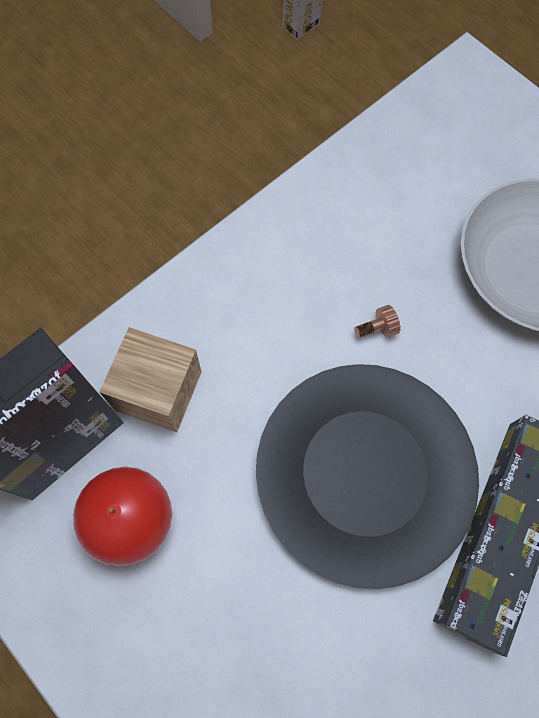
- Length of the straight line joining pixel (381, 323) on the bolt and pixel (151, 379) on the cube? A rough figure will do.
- 8 inches
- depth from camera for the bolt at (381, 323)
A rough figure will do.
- 22 inches
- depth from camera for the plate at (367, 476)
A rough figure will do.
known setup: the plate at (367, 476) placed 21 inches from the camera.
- 21 inches
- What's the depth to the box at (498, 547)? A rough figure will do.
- 19 inches
